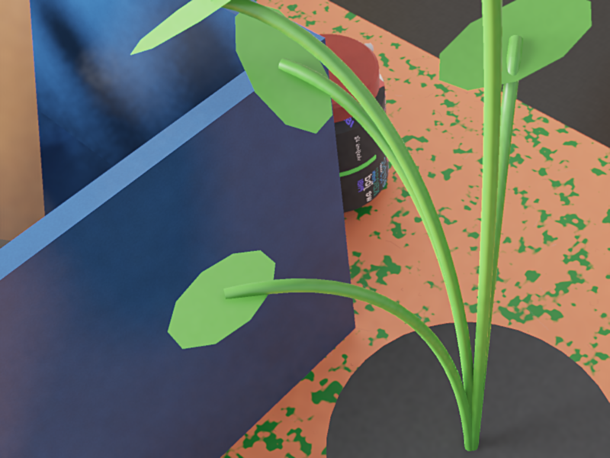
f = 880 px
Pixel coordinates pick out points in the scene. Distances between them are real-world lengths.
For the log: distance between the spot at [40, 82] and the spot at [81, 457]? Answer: about 34.2 centimeters
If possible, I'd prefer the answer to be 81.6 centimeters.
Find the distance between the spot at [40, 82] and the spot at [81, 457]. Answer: about 34.2 centimeters
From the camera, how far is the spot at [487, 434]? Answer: about 36.7 centimeters
